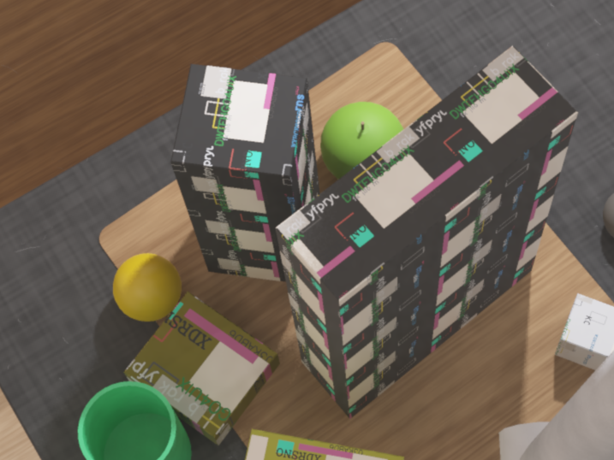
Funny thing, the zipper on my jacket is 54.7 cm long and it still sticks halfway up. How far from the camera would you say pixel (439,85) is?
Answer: 117.4 cm
